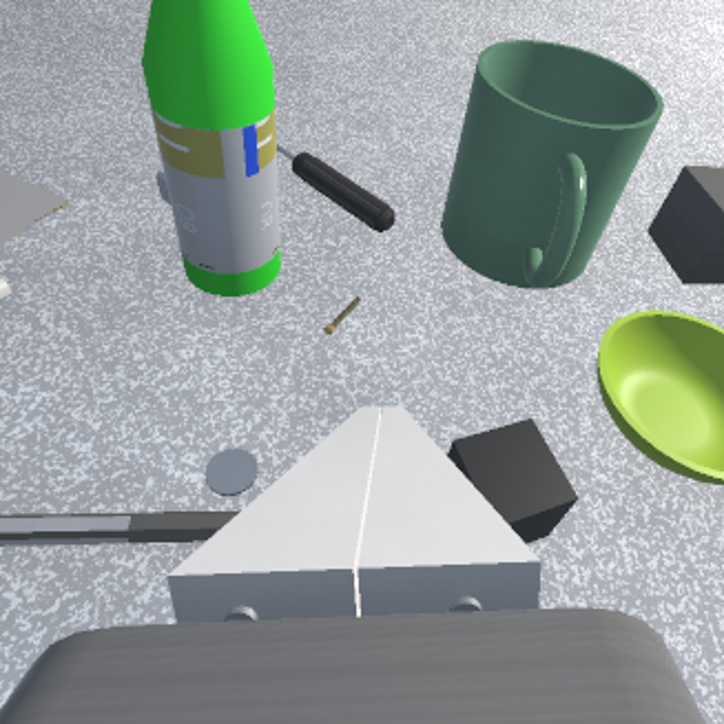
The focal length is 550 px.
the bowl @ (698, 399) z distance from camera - 24.3cm
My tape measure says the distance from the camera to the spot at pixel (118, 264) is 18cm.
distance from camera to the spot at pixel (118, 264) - 18cm
